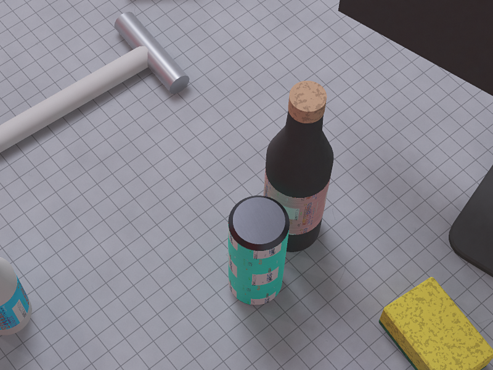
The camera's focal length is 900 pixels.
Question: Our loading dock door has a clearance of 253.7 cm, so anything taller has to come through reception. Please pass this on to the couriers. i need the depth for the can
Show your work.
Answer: True span ≈ 5.1 cm
Edge pixels: (228, 250), (286, 250)
Span in pixels = 286 - 228 = 58 px
Distance from the camera = focal length × true span / span in pixels = 900 × 5.1 / 58 = 79.1 cm
